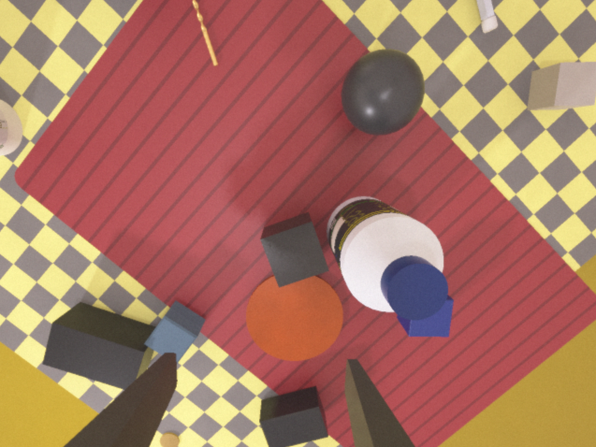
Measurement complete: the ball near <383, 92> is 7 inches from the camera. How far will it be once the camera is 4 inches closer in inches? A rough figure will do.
It works out to 3 inches.

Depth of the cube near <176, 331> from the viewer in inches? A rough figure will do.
9 inches.

